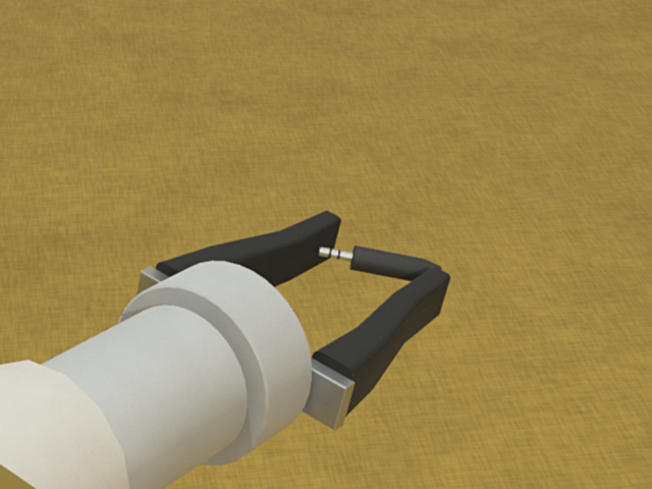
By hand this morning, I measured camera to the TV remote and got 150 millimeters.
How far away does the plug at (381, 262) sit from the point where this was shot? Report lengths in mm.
643 millimeters.
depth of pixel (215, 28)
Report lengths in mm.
1472 millimeters.
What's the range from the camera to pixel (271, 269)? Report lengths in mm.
623 millimeters.
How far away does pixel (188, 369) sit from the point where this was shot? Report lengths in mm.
514 millimeters.
